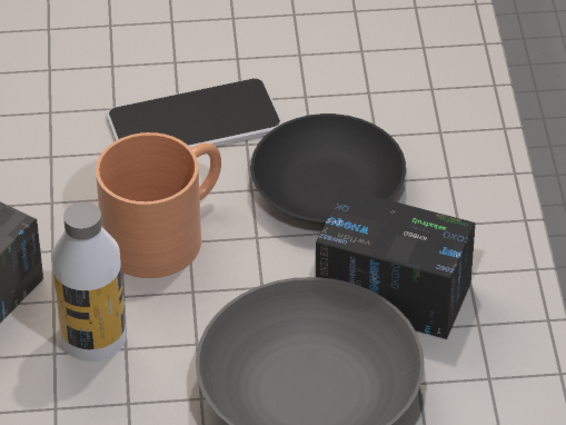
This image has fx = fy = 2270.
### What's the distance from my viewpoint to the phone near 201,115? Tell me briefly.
The depth is 6.9 feet.

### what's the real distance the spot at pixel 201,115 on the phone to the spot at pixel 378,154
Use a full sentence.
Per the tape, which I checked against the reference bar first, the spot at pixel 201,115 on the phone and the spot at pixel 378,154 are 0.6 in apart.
Roughly 0.6 feet. The 0.6 in figure must have the wrong number or unit.

